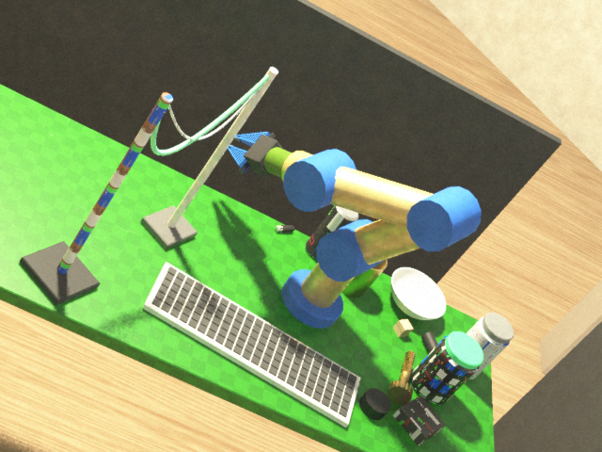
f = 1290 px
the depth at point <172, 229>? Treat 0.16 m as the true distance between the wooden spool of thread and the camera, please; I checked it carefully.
2.48 m
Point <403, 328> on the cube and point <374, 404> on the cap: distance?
0.25 m
